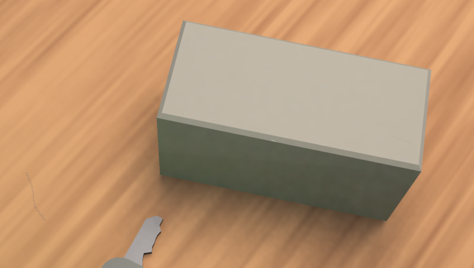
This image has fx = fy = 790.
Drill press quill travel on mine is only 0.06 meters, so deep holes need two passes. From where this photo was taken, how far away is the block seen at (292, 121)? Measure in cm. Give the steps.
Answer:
Actual span ≈ 9.0 cm
Opposite edges: (162, 96), (423, 148)
Apparent span = sqrt((423 - 162)^2 + (148 - 96)^2) = 266 px
Distance = focal length * actual span / apparent span = 790 * 9.0 / 266 = 26.7 cm
